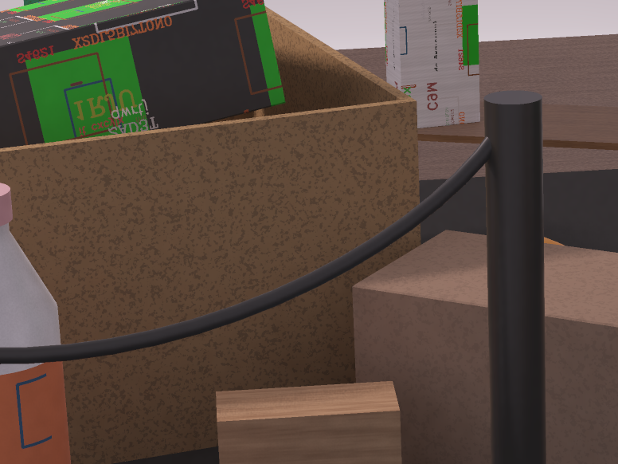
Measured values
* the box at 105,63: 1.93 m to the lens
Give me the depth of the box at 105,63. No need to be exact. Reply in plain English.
The z-distance from the camera to the box at 105,63 is 1.93 m.
